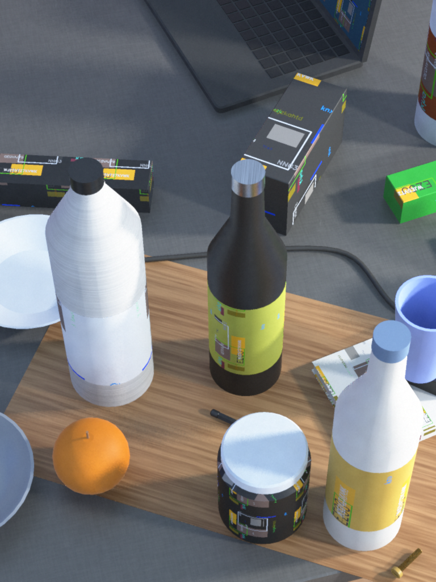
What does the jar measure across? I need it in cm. Something like 8.4 cm.
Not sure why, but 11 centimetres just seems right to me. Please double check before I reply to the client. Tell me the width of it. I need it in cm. It's about 8.4 cm across.
